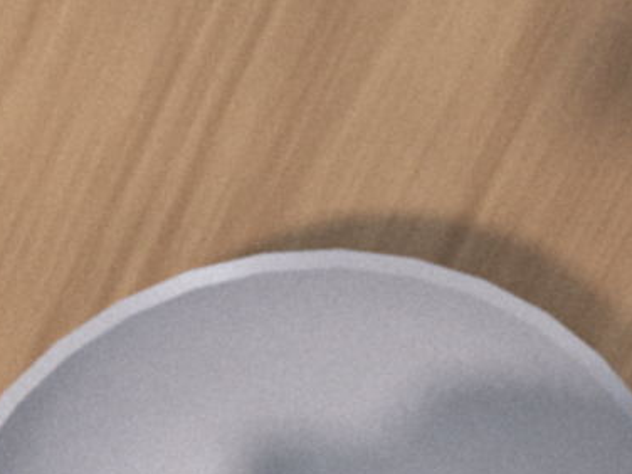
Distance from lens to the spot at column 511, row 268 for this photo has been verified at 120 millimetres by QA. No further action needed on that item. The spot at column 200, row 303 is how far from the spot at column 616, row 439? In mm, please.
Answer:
61 millimetres
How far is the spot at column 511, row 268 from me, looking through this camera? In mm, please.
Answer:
120 millimetres
